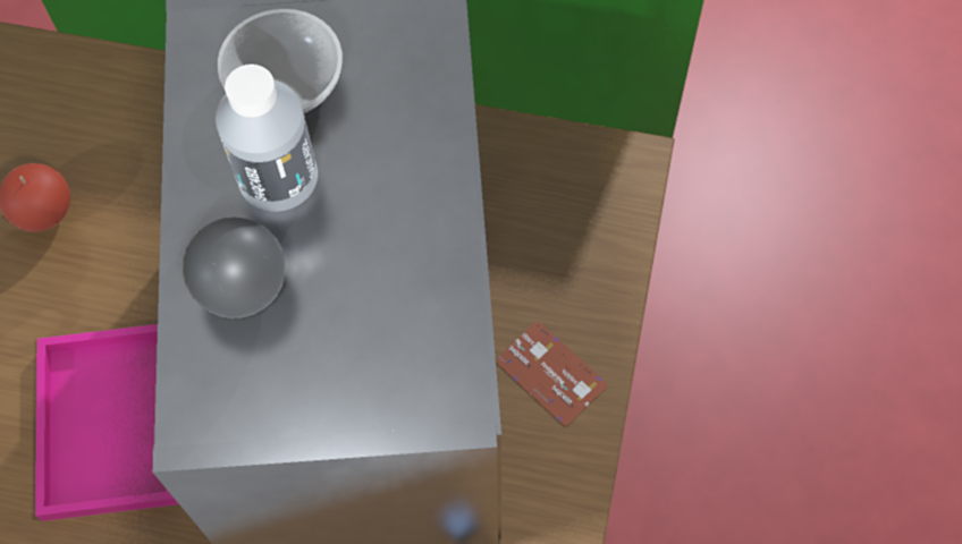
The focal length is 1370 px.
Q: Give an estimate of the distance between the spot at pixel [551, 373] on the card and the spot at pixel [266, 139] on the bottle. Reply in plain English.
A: Estimated: 418 millimetres.
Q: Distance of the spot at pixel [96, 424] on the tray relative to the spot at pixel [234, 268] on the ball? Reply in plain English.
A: My estimate is 387 millimetres.
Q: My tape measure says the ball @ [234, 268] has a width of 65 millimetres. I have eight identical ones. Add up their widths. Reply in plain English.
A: That comes to 520 millimetres.
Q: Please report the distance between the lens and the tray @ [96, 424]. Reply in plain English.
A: The camera is 1190 millimetres from the tray @ [96, 424].
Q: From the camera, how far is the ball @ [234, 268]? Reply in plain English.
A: It's 868 millimetres away.
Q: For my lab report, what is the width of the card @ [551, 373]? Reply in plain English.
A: 53 millimetres wide.
